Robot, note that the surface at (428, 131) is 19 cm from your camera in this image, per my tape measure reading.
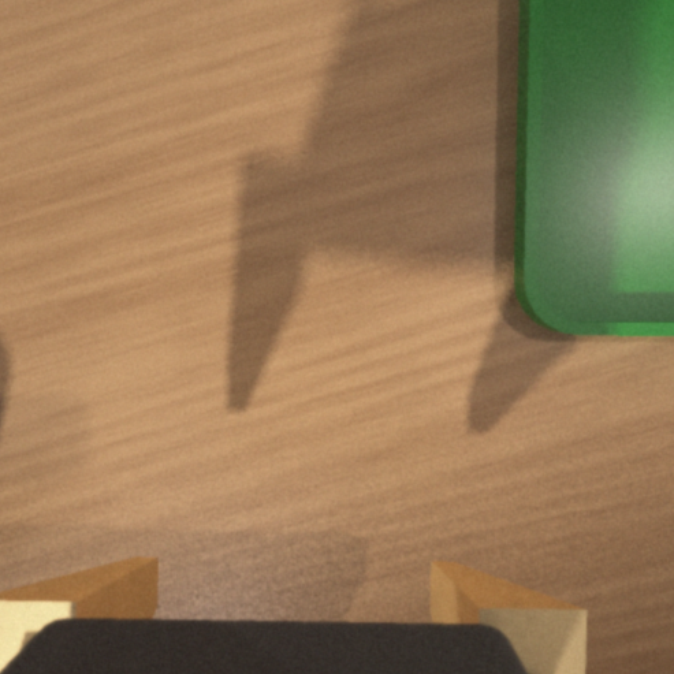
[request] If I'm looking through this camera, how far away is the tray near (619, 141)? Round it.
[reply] 18 cm
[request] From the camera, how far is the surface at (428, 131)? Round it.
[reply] 19 cm
